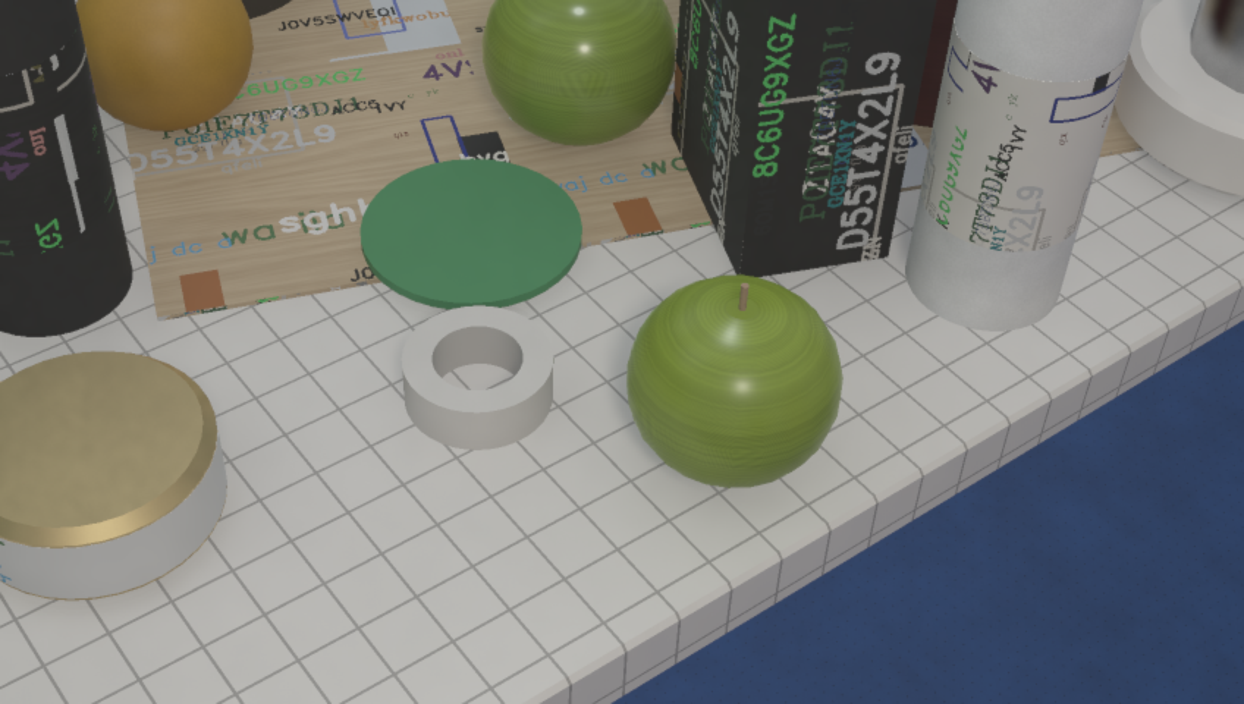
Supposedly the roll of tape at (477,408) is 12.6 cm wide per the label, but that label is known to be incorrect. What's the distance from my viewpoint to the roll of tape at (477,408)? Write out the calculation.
True span ≈ 5.1 cm
Edges: (404, 378), (552, 378)
Apparent span = 552 − 404 = 148 px
Focal length ≈ 1760 px
Depth = focal length × true span / apparent span = 1760 × 5.1 / 148 = 60.6 cm
